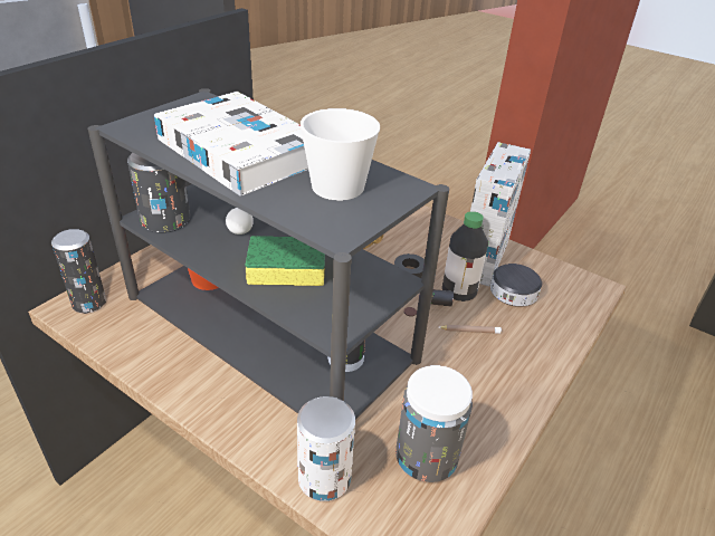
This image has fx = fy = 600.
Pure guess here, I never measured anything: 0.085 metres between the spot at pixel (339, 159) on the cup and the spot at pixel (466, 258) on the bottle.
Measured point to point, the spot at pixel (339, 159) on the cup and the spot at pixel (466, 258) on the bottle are 0.395 metres apart.
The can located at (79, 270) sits 0.915 metres from the camera.
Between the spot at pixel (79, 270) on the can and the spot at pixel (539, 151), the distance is 1.397 metres.
